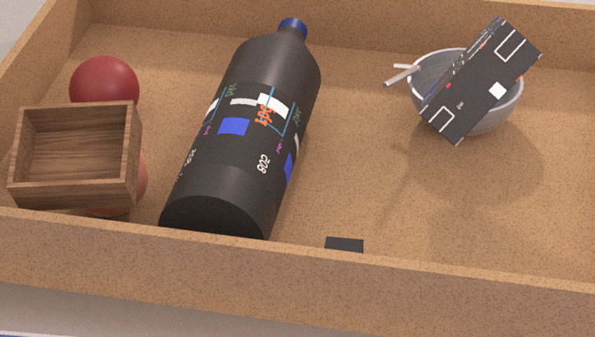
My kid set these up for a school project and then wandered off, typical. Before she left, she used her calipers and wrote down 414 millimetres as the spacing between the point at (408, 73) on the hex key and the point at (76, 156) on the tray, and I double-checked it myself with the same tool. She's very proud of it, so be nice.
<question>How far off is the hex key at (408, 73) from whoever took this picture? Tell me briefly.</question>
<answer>The hex key at (408, 73) sits 1361 millimetres from the camera.</answer>
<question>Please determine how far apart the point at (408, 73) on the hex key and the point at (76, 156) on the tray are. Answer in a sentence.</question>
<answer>As the crow flies, the point at (408, 73) on the hex key to the point at (76, 156) on the tray is 414 millimetres.</answer>
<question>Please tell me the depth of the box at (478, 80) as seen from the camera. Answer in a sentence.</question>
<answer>The range from the camera to the box at (478, 80) is 1090 millimetres.</answer>
